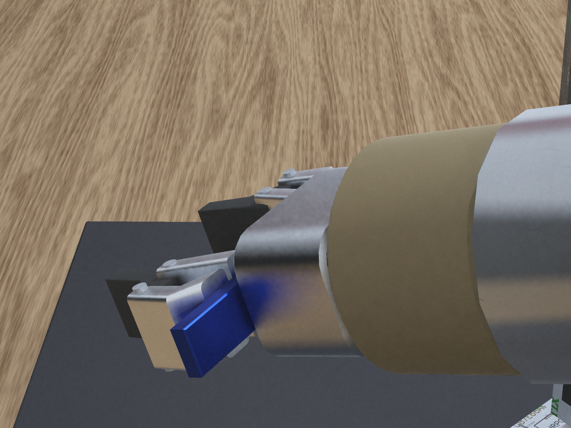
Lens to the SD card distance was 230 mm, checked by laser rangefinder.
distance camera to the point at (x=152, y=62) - 3385 mm.
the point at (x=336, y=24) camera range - 3682 mm.
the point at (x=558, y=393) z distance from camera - 631 mm.
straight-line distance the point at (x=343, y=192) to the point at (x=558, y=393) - 296 mm.
